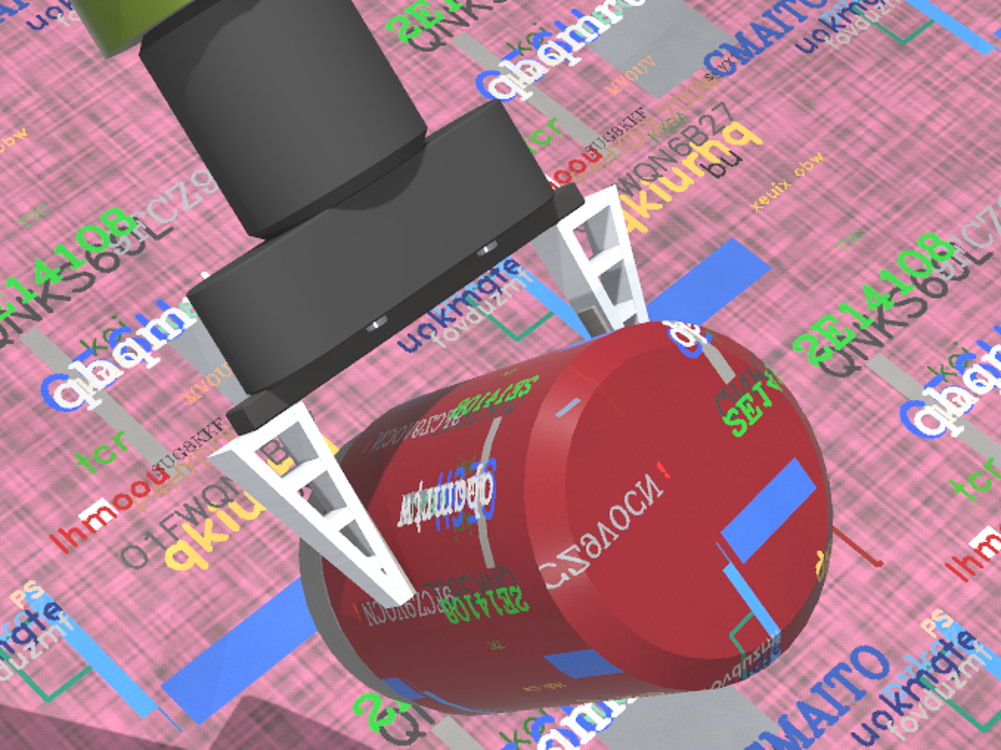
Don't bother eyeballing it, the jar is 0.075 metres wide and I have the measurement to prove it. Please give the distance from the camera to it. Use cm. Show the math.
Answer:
Physical size ~ 7.5 cm (given)
Endpoints: (545, 354), (584, 703)
Size in pixels = sqrt((584 - 545)**2 + (703 - 354)**2) = 351 px
Focal length ~ 2600 px
Depth = focal length * physical size / size in pixels = 2600 * 7.5 / 351 = 55.6 cm
